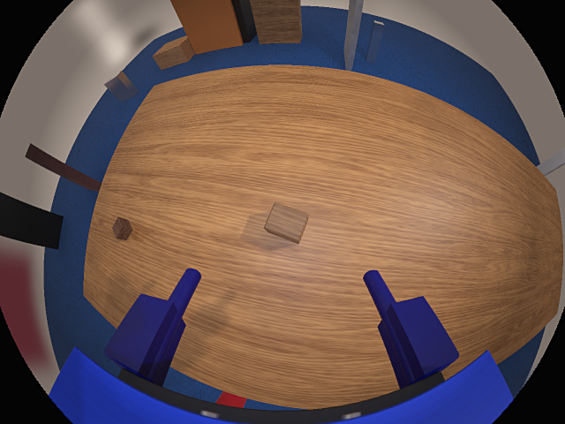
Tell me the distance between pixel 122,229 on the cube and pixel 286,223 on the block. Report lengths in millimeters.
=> That's roughly 271mm.
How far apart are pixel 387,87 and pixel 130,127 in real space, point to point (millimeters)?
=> It's about 605mm.
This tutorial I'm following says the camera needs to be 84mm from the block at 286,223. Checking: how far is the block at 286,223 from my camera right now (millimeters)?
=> 191mm from the camera.
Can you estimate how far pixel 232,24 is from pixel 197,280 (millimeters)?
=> 2498mm or so.
